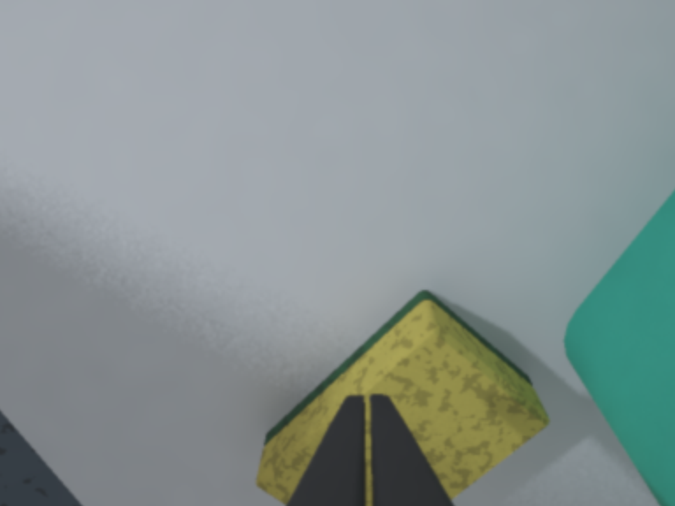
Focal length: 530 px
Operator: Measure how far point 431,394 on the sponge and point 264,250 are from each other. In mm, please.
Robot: Looks like 70 millimetres.
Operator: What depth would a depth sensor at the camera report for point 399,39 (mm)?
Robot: 145 millimetres, roughly.
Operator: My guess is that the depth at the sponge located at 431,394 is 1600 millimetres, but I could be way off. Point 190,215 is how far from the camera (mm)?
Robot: 169 millimetres or so.
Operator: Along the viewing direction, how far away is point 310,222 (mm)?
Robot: About 169 millimetres from the camera.
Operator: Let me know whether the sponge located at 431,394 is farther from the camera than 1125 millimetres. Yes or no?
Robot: no
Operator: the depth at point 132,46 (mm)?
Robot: It's 149 millimetres away.
